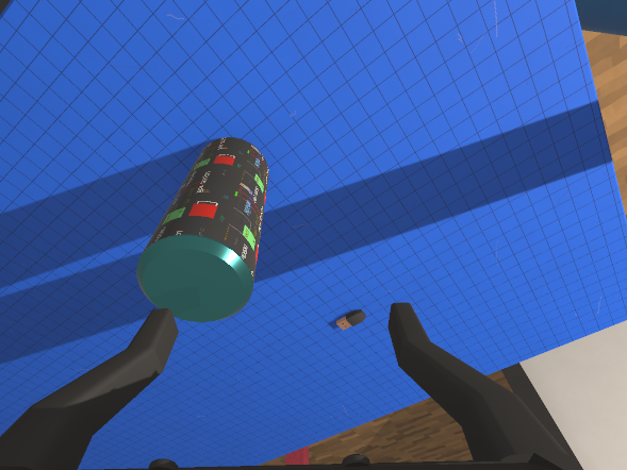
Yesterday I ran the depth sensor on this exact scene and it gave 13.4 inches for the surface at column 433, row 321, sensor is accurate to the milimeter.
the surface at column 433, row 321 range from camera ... 13.4 inches
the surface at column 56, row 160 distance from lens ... 9.4 inches
